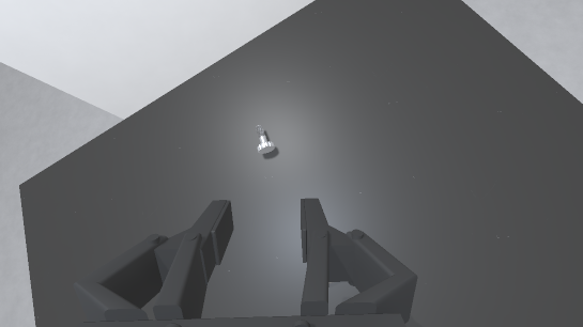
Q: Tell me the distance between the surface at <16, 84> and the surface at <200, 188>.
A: 2.305m
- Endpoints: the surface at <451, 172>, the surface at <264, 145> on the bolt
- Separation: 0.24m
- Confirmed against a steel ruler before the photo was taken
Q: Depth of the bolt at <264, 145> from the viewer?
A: 0.322m
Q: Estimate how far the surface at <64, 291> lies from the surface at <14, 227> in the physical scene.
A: 1.597m
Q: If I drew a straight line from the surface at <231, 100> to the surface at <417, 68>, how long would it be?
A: 0.283m
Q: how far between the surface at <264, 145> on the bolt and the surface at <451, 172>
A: 0.24m
